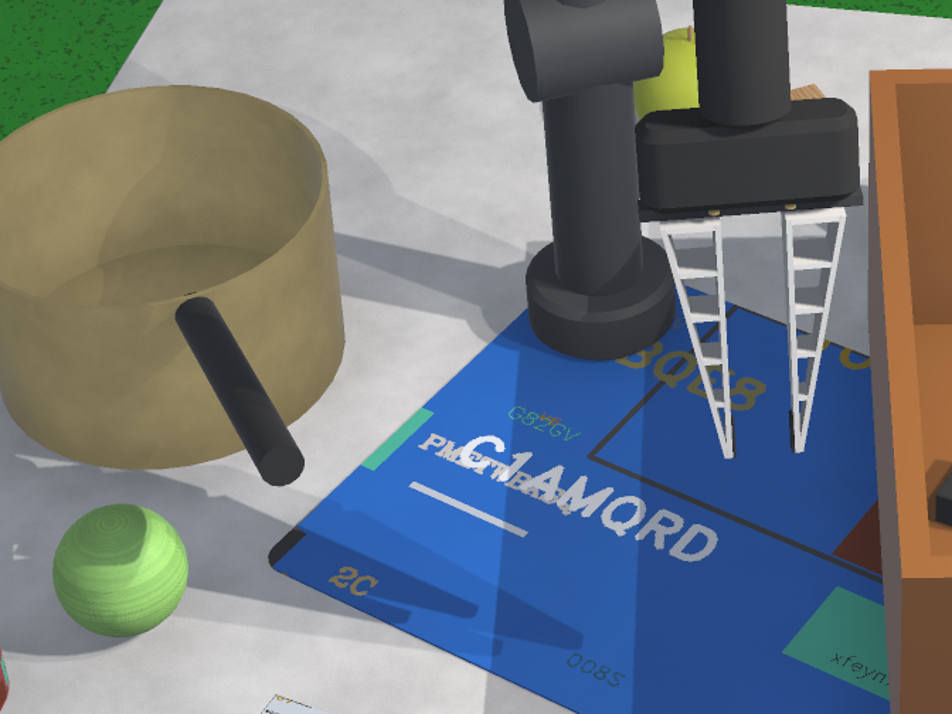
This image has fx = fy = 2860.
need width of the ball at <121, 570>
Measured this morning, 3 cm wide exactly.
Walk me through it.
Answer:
Physical size = 3.0 cm (your figure)
Answer: 3.0 cm
